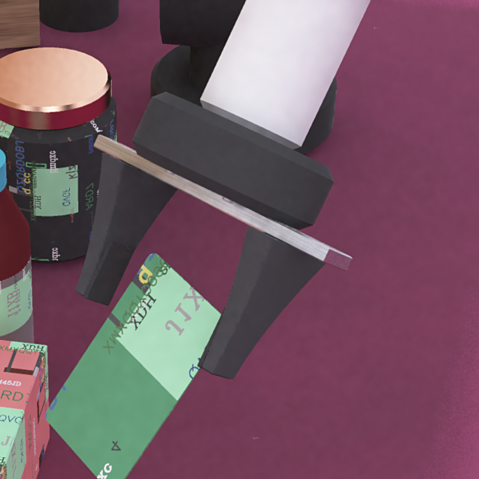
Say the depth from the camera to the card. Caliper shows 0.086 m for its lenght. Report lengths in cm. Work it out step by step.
Real size = 8.6 cm (your figure)
Opposite edges: (78, 456), (191, 286)
Size in pixels = sqrt((191 - 78)^2 + (456 - 286)^2) = 204 px
Focal length: about 1600 px
Depth = focal length * real size / size in pixels = 1600 * 8.6 / 204 = 67.5 cm
